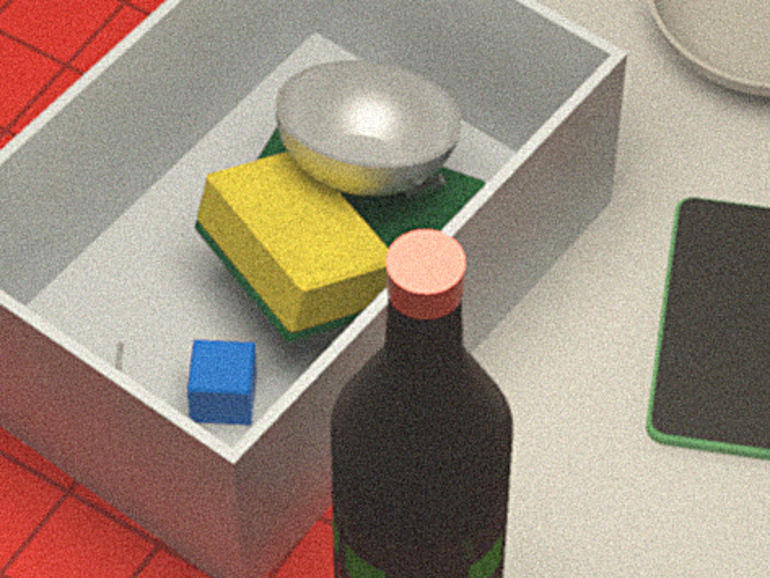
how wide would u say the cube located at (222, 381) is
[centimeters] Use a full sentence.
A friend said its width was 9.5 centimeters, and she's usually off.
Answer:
The cube located at (222, 381) measures 3.2 centimeters across.
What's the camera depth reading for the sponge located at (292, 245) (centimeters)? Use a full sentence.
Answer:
Measured from the camera, the sponge located at (292, 245) is 133.6 centimeters away.
